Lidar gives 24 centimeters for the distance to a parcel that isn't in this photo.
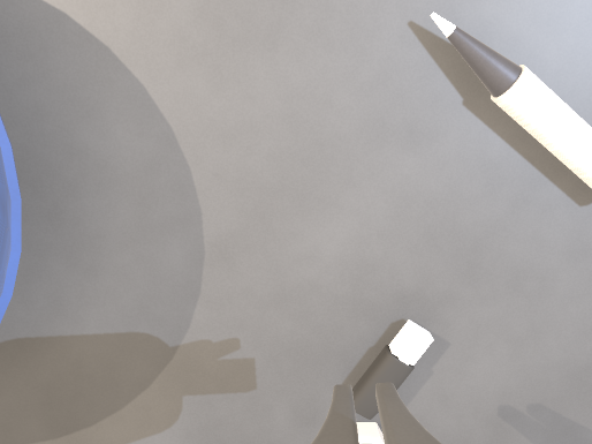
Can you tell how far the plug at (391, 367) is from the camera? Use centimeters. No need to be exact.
20 centimeters
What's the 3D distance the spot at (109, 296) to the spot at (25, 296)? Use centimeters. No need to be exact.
3 centimeters
